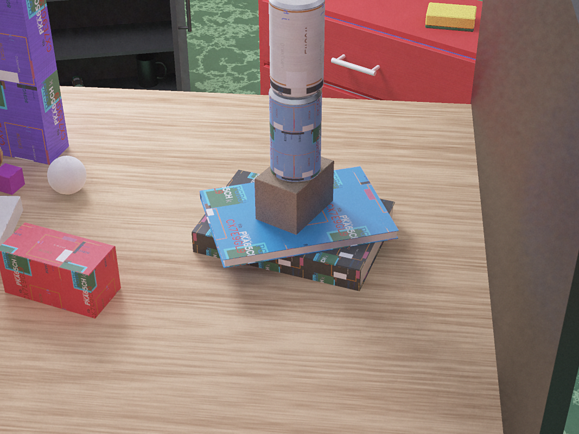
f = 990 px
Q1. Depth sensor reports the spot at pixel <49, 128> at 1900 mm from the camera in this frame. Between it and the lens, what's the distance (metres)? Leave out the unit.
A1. 1.9

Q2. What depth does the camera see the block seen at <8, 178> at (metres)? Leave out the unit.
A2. 1.827

